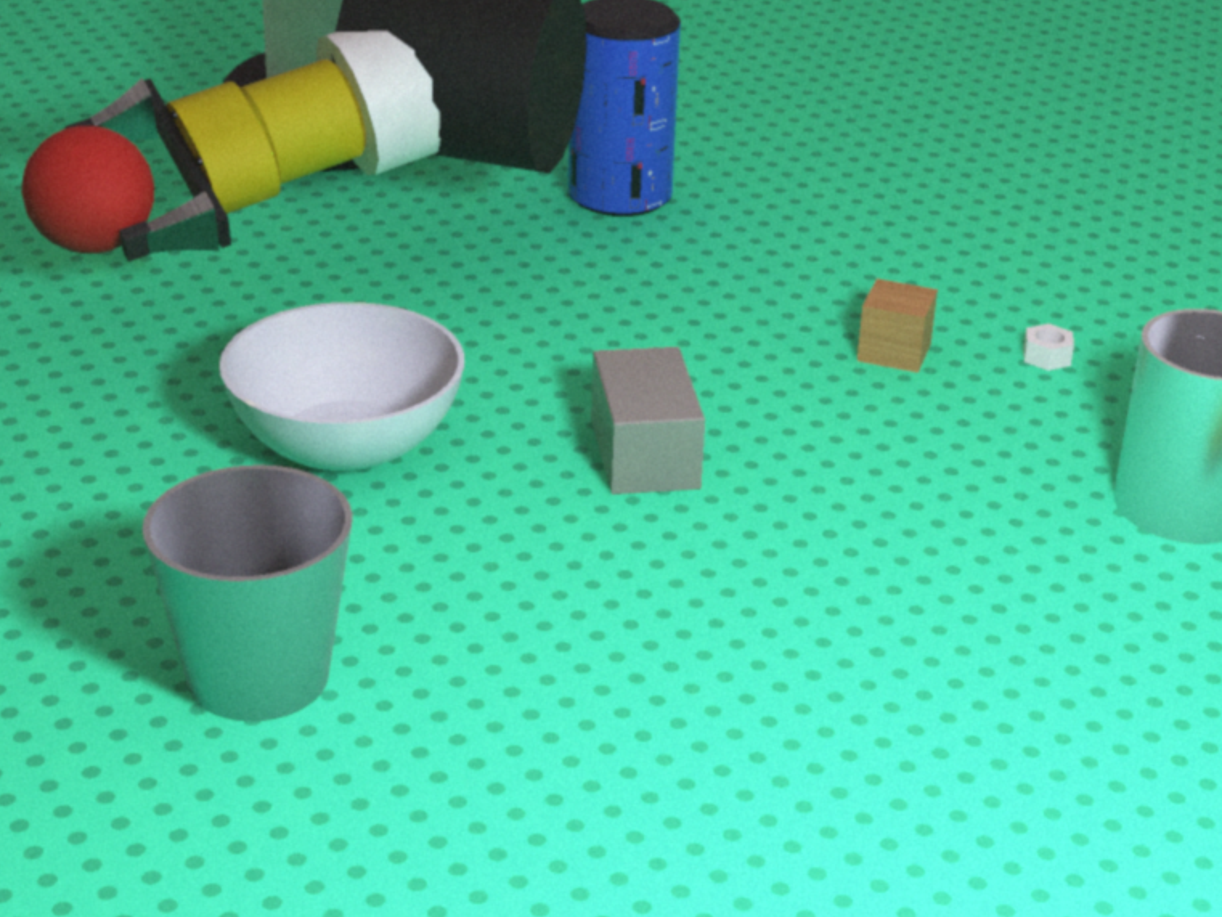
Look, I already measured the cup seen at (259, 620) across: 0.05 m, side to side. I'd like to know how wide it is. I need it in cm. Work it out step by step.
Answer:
True span ≈ 5.0 cm (given)
So the width is 5.0 cm.
